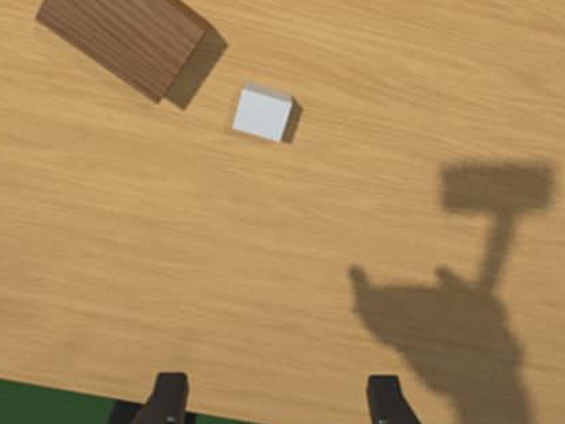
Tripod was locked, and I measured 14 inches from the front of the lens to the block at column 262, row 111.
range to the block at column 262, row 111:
14 inches
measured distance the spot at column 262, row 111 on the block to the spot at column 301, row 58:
2 inches
